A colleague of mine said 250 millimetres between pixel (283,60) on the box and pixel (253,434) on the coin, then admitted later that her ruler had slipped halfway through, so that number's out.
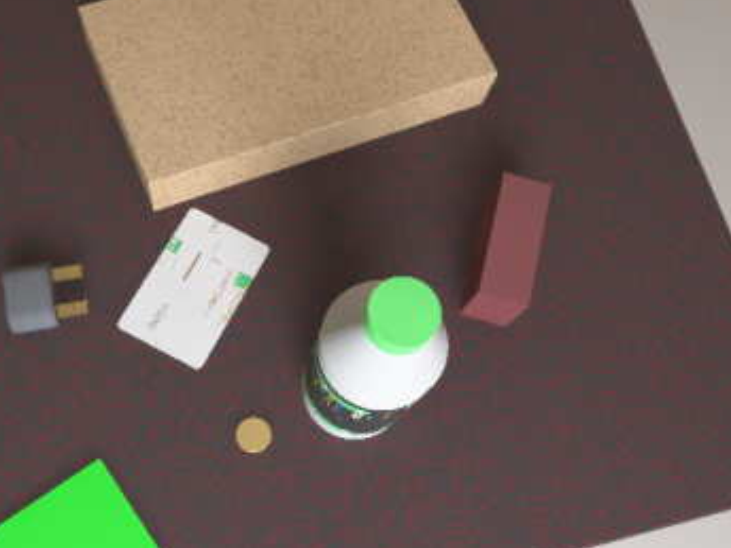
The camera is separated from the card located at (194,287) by 447 millimetres.
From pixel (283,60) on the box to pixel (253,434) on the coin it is 222 millimetres.
